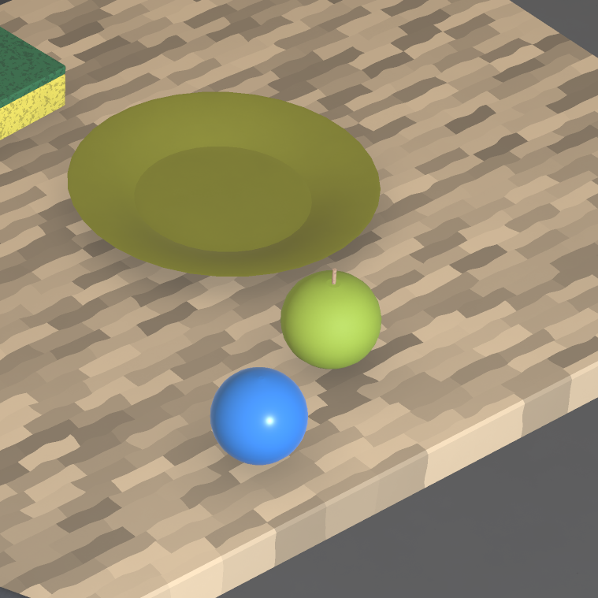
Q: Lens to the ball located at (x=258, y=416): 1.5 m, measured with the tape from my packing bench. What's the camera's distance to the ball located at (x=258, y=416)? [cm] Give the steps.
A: Distance: about 150.0 cm (from the question)
So the depth is 150.0 cm.
